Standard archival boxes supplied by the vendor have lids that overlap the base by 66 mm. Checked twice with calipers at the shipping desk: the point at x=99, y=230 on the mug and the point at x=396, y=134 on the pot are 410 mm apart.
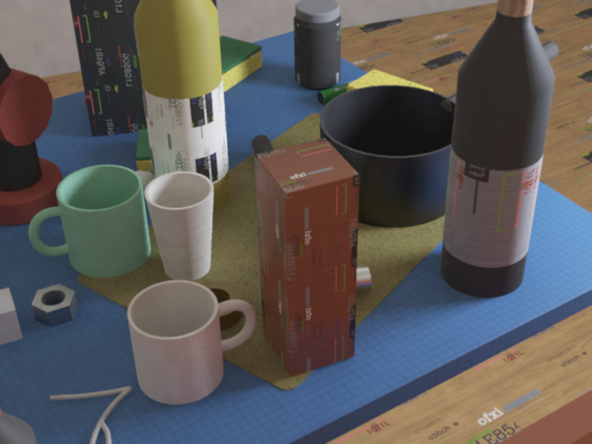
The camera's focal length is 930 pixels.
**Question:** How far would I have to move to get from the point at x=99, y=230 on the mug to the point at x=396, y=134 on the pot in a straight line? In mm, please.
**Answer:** 410 mm.

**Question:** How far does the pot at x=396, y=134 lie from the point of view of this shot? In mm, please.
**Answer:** About 1175 mm.

